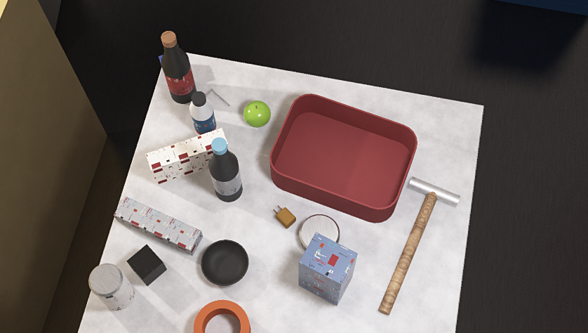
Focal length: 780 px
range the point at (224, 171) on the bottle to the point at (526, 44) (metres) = 1.41
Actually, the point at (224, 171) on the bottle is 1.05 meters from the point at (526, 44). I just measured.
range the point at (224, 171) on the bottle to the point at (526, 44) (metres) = 1.05
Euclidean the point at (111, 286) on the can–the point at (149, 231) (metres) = 0.13
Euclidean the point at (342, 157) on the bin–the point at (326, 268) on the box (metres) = 0.26
